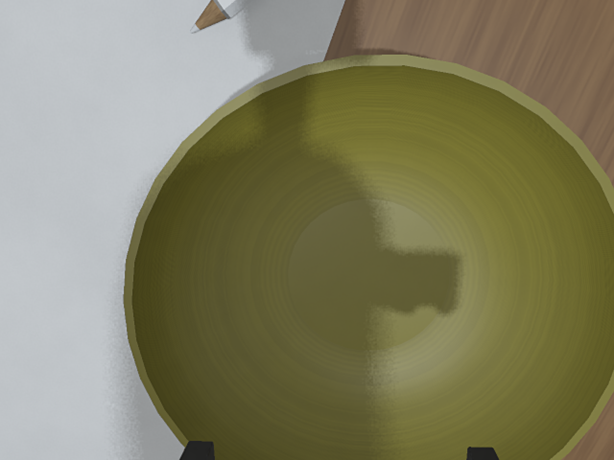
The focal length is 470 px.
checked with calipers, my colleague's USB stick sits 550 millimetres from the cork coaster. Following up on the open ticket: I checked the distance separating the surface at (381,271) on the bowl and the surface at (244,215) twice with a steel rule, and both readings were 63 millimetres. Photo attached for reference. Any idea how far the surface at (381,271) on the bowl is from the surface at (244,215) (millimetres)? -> 63 millimetres
